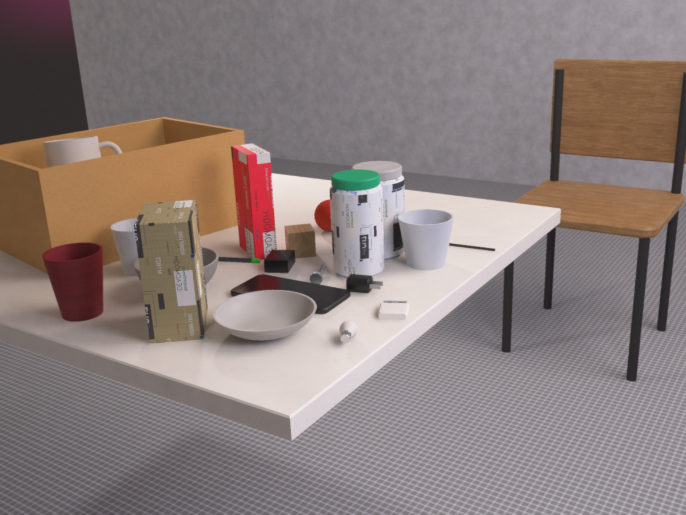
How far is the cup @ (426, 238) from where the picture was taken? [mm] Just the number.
1143
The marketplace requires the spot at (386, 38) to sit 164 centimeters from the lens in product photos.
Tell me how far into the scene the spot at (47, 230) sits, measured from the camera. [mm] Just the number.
1176
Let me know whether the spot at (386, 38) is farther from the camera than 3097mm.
Yes.
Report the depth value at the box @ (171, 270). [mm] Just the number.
939
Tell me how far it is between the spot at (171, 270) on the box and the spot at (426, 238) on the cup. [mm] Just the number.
389
